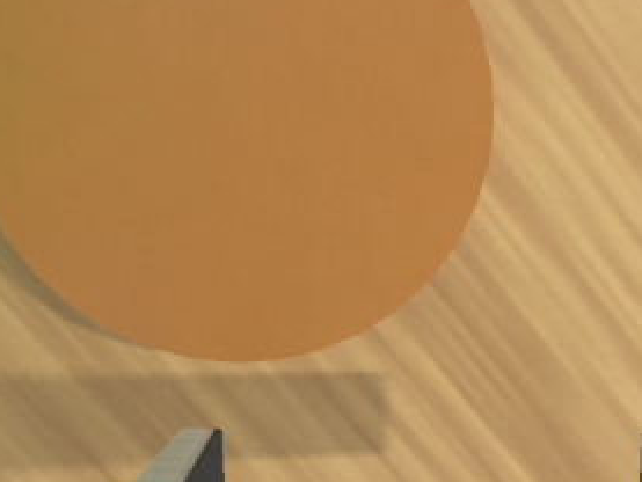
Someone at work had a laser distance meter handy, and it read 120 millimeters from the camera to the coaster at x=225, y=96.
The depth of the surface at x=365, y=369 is 131 millimeters.
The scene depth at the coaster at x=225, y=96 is 120 millimeters.
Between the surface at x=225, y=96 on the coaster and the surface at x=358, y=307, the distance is 31 millimeters.
